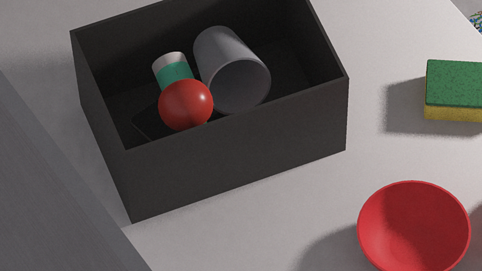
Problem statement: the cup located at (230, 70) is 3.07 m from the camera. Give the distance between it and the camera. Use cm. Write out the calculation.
Distance from the camera = 307.0 cm (from the question)
There's nothing to calculate: the depth is 307.0 cm.
